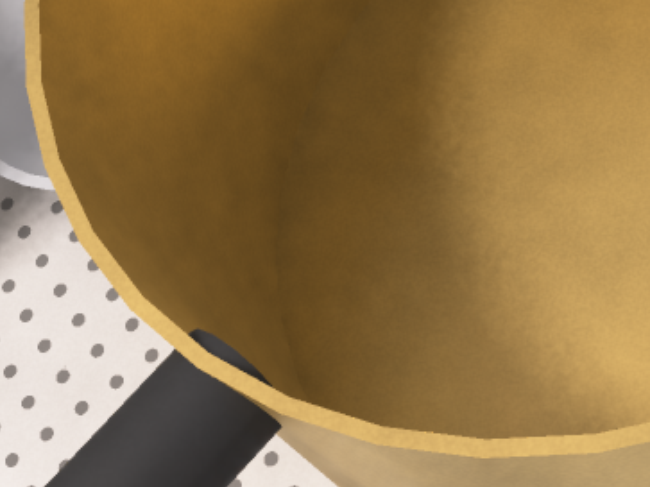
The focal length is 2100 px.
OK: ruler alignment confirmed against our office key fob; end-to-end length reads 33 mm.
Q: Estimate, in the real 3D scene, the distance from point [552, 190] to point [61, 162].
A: 132 mm.
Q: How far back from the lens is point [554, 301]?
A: 446 mm.
